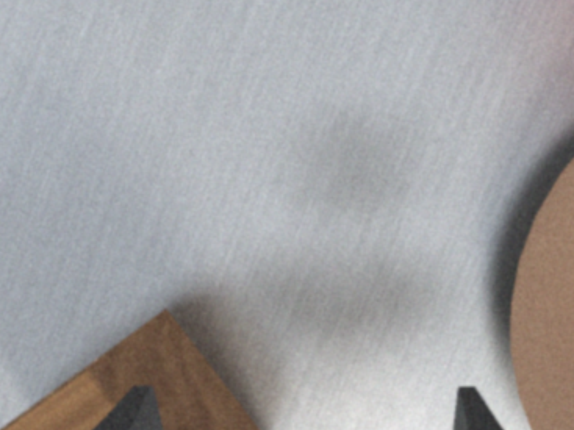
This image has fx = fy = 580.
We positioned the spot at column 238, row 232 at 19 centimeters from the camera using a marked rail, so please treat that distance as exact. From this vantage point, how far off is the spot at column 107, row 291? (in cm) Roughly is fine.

That's 20 centimeters.

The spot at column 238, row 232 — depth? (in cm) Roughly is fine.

It's 19 centimeters.

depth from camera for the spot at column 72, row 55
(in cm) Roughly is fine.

Depth: 19 centimeters.

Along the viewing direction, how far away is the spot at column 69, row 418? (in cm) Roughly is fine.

14 centimeters from the camera.

